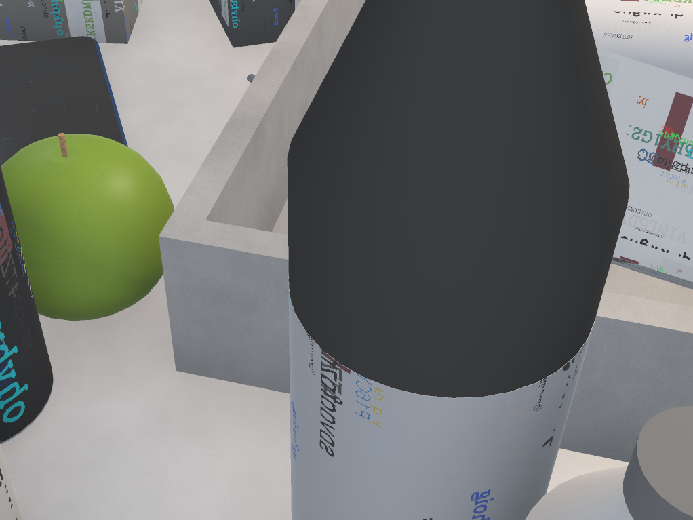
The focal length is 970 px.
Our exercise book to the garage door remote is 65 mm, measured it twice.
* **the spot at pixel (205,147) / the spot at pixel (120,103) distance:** 69 mm.
